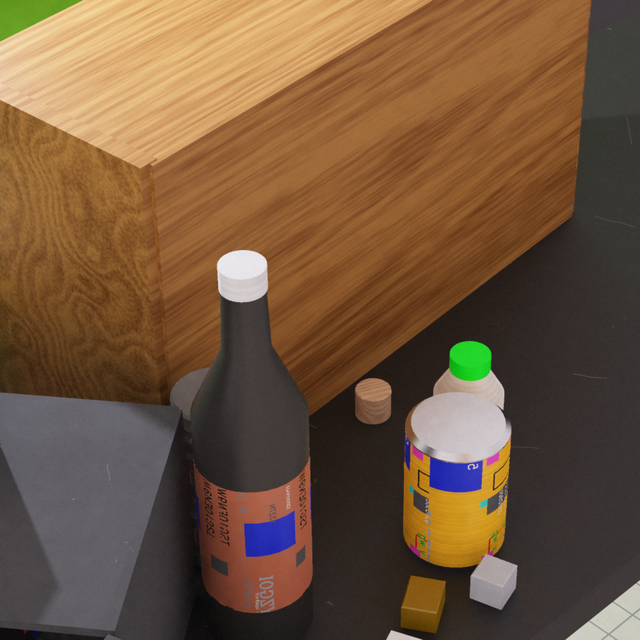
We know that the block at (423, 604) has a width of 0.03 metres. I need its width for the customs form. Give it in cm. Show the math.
Actual span ≈ 3.0 cm (as stated)
Answer: 3.0 cm
